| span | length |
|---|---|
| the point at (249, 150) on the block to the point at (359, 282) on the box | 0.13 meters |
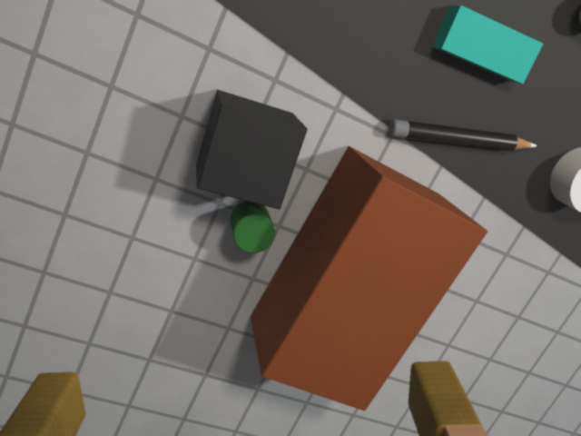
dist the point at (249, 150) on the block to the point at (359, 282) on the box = 0.13 meters
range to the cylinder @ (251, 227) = 0.428 meters
